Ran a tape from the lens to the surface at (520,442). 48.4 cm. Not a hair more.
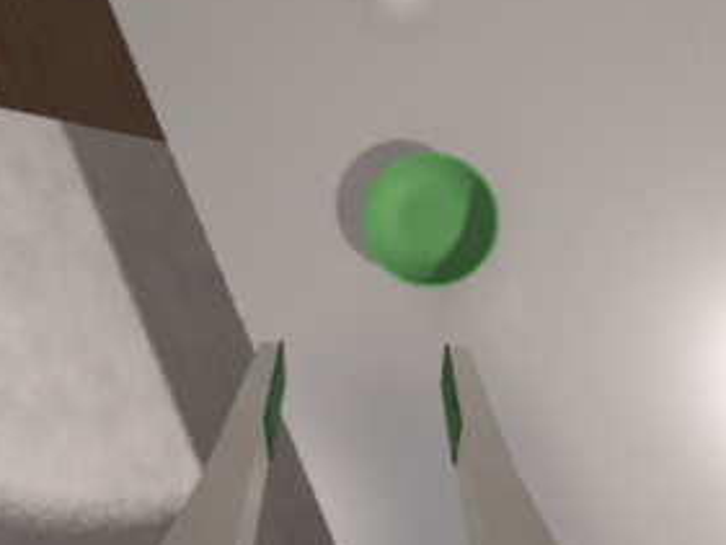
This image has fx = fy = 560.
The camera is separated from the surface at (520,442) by 48.4 cm.
